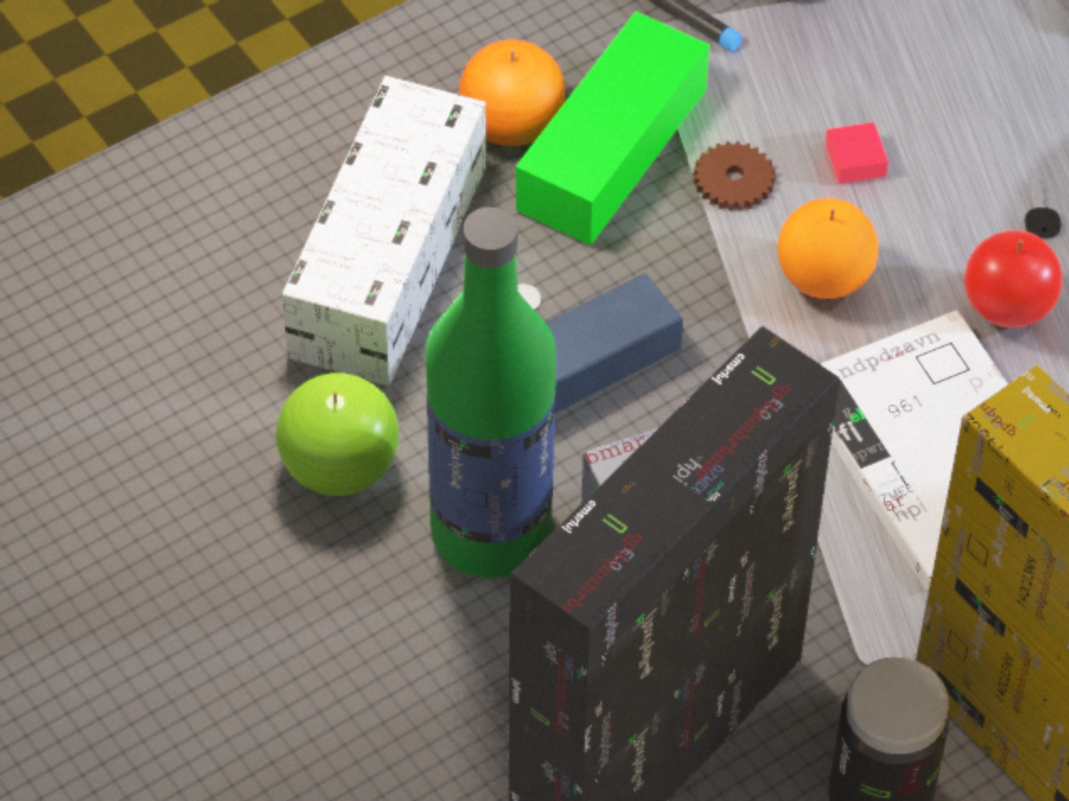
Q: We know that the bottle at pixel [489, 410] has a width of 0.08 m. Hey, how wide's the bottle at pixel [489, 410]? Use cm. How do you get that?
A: Real size = 8.0 cm, as given
So the width is 8.0 cm.
